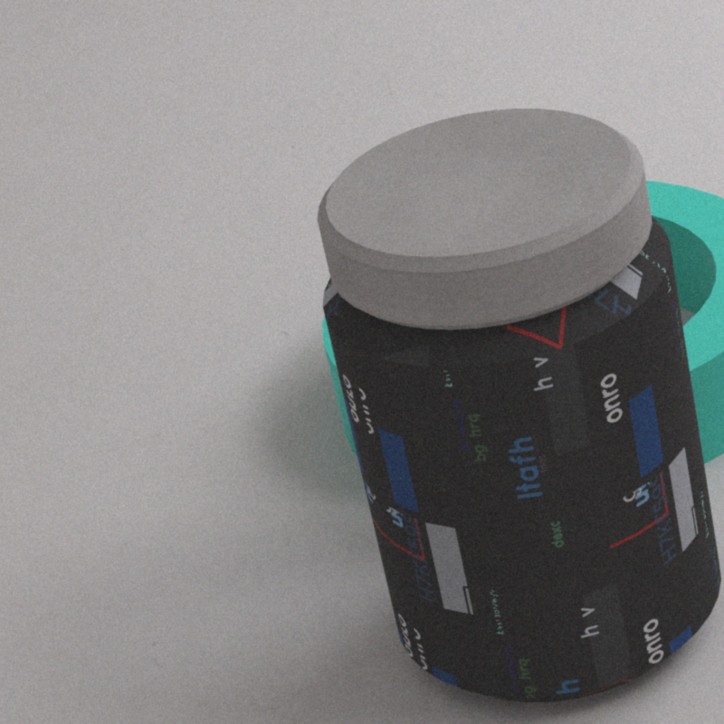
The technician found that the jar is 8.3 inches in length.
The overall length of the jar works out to 8.3 inches.
